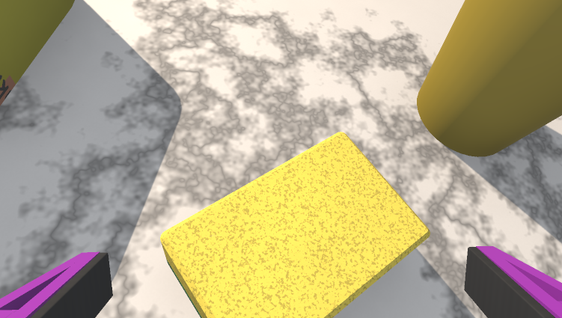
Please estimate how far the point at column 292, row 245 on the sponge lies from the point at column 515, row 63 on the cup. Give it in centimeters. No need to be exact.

approx. 12 cm

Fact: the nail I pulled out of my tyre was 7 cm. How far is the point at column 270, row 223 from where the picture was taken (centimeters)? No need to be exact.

approx. 15 cm

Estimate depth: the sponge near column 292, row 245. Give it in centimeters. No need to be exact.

approx. 14 cm

